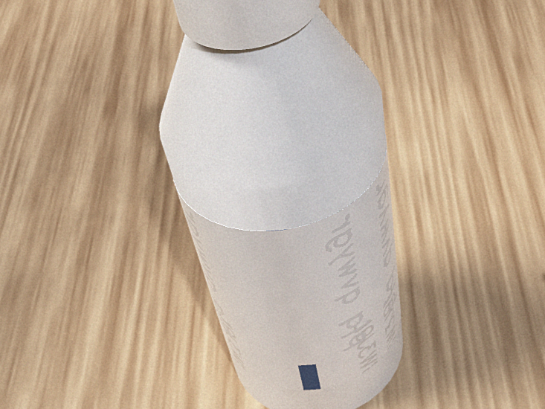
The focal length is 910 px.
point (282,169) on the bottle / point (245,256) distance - 2.9 centimetres
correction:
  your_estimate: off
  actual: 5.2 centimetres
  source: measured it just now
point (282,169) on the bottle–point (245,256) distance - 5.2 centimetres
